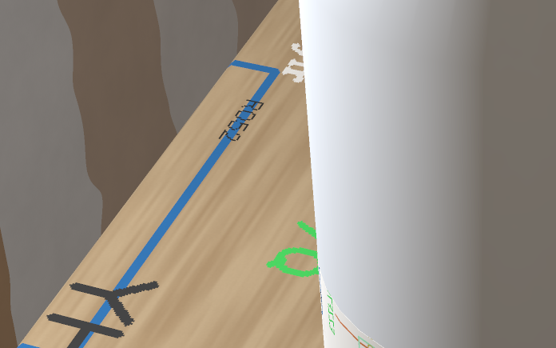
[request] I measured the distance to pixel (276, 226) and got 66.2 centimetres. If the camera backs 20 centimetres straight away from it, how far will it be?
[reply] Going by the figure you gave, it's 86.2 centimetres.
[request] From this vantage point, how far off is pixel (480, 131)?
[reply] The z-distance from the camera to pixel (480, 131) is 34.4 centimetres.
